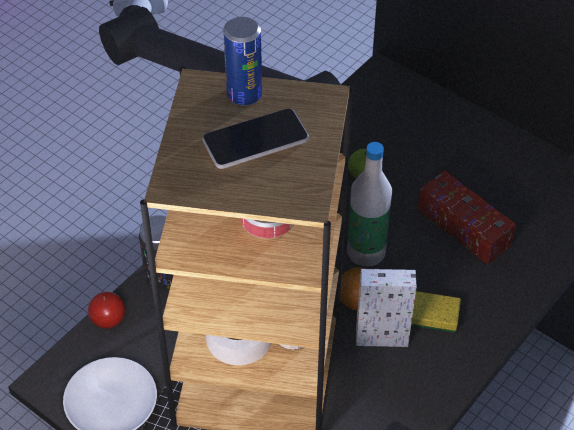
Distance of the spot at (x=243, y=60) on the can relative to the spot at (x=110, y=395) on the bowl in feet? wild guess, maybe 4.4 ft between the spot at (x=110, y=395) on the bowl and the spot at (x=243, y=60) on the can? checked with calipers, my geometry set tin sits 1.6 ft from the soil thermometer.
I get 2.5 ft.

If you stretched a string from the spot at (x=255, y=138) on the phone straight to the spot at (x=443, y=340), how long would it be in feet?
About 2.3 ft apart.

